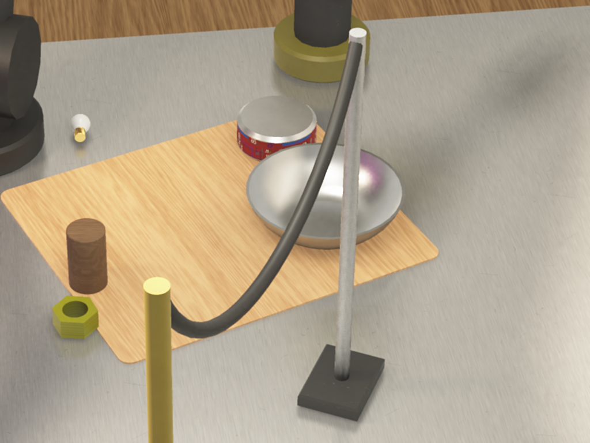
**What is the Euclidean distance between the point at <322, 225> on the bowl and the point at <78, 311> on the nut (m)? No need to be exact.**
about 0.3 metres

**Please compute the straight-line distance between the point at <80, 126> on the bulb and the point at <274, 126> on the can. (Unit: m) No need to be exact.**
about 0.2 metres

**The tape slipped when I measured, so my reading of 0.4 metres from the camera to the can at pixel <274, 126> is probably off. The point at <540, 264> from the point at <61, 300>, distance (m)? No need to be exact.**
about 0.5 metres

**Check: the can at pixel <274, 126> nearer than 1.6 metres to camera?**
no

